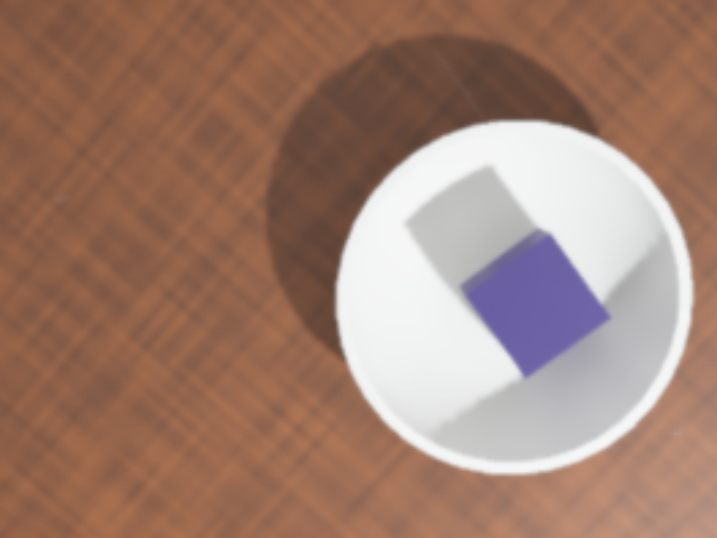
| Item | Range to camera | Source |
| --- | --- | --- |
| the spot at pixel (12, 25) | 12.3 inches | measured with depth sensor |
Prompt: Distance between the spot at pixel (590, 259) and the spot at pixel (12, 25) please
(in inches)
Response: 6.2

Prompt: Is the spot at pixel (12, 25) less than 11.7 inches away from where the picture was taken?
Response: No.

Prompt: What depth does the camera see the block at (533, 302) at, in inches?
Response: 11.2

